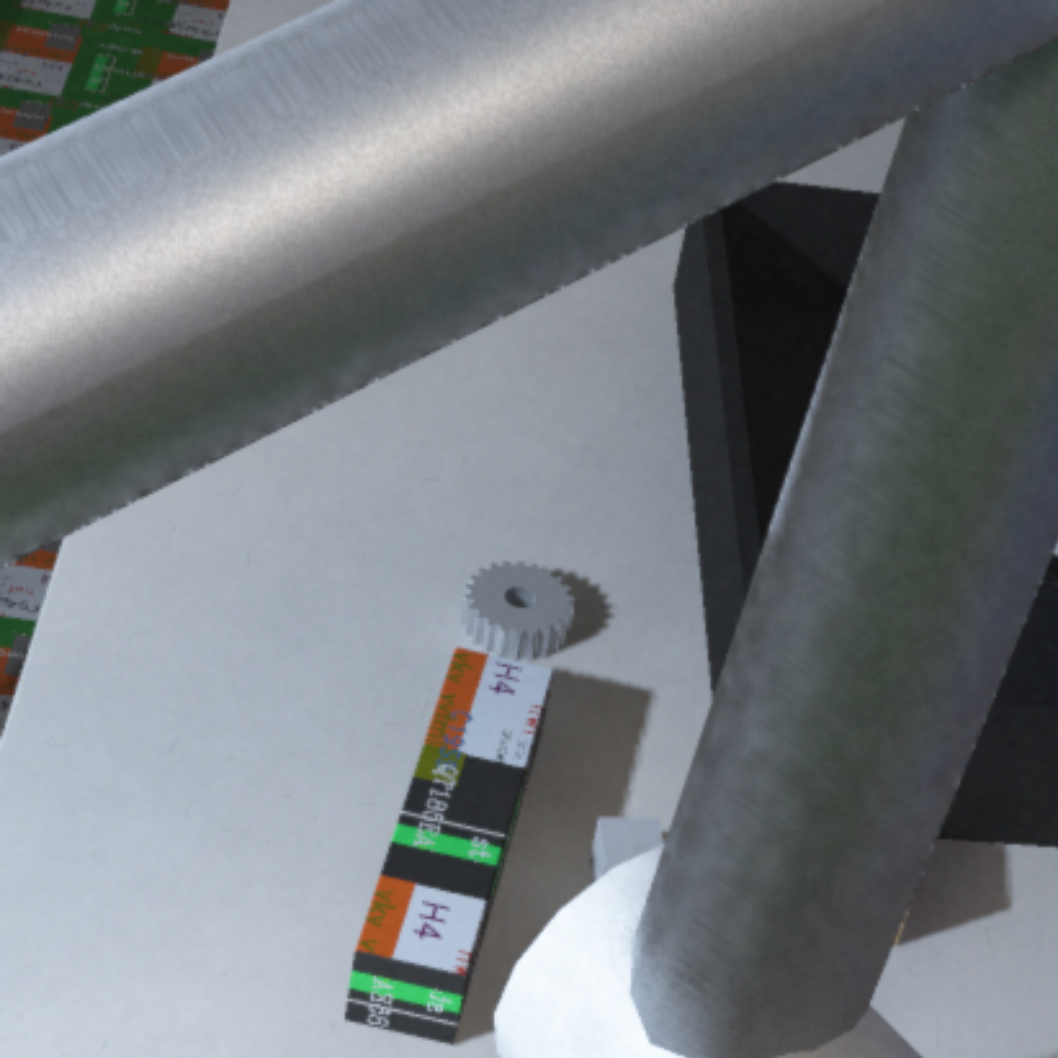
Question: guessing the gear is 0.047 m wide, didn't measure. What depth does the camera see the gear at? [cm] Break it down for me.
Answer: Actual size ≈ 4.8 cm
Opposite edges: (465, 602), (569, 619)
Size in pixels = sqrt((569 - 465)^2 + (619 - 602)^2) = 105 px
Focal length ≈ 2950 px
Depth = focal length * actual size / size in pixels = 2950 * 4.8 / 105 = 134.9 cm
